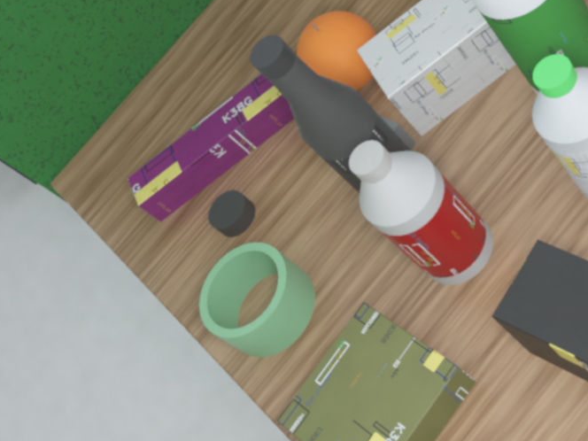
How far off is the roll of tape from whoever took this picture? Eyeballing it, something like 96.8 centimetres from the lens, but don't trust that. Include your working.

Physical size ≈ 10.3 cm
Edges: (211, 269), (303, 330)
Apparent size = √((303 − 211)² + (330 − 269)²) = 110 px
Focal length ≈ 1110 px
Depth = focal length × physical size ÷ apparent size = 1110 × 10.3 ÷ 110 = 103.9 cm
